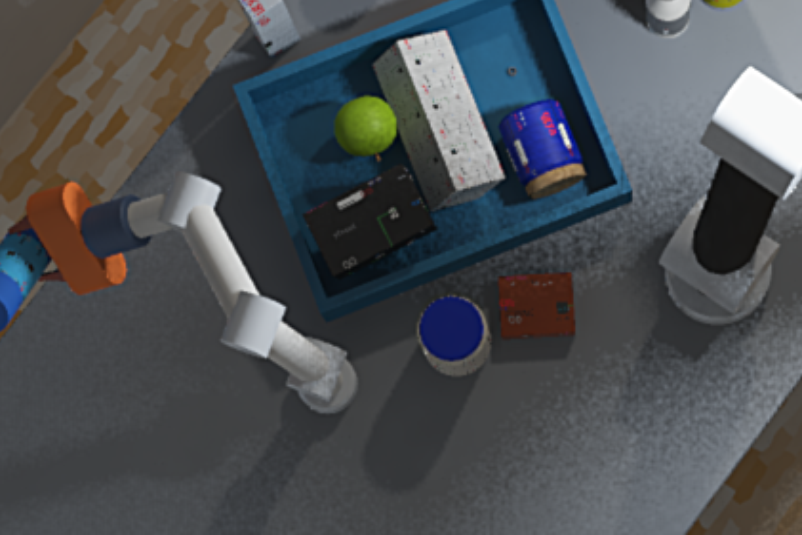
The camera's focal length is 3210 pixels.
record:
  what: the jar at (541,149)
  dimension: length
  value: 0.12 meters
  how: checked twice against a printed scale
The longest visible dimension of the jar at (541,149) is 0.12 meters.
